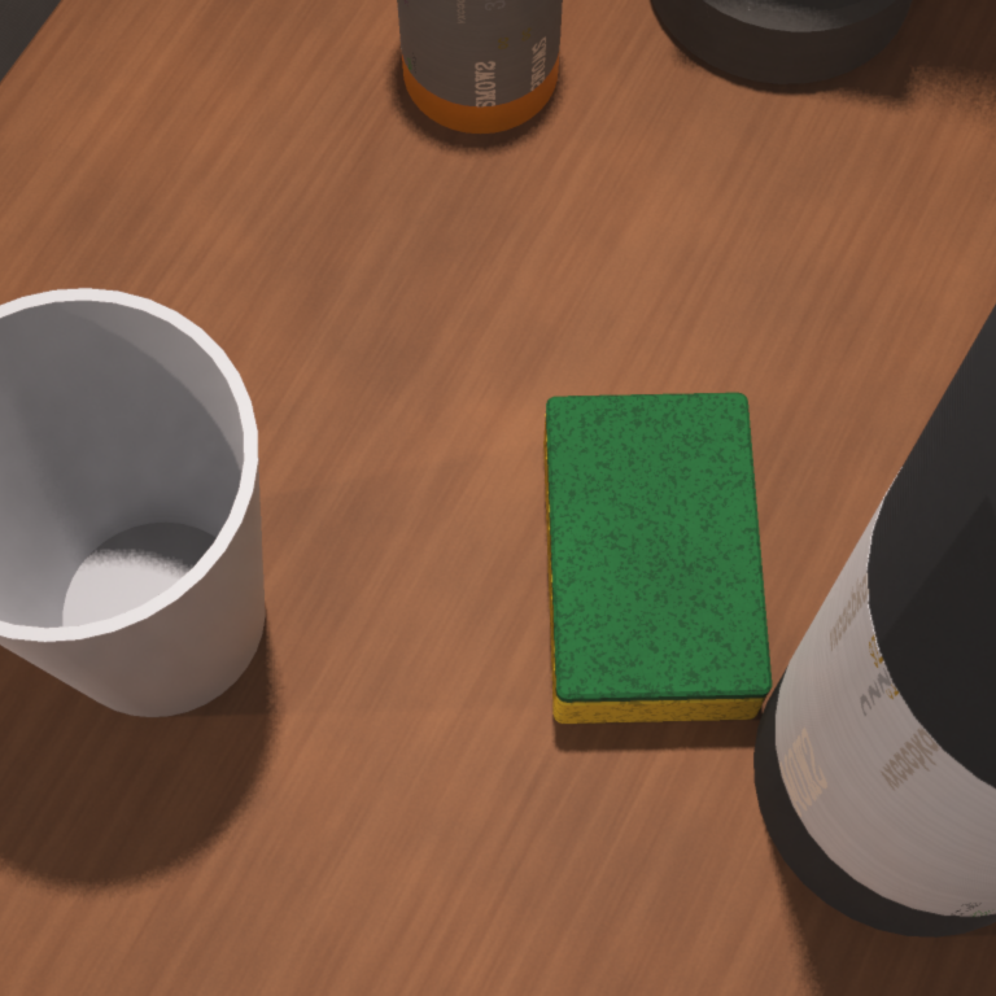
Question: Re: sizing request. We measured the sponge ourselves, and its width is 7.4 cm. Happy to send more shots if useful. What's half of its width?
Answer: 3.7 cm.

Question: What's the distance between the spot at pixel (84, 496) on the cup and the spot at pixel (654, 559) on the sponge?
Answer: 20.1 cm.

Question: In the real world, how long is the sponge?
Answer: 11.6 cm.

